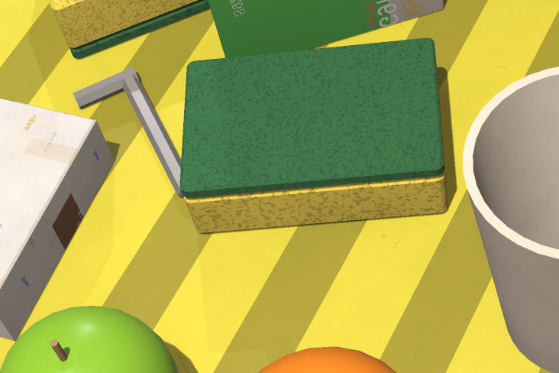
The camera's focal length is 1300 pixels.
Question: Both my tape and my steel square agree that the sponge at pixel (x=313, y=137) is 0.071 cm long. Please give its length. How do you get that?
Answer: 0.071 cm can't be right, so I'll go by the picture.
Depth ≈ 48.1 cm
Endpoints: (181, 146), (441, 124)
Apparent size = √((441 - 181)² + (146 - 124)²) = 261 px
True size = depth × apparent size / focal length = 48.1 × 261 / 1300 = 9.7 cm
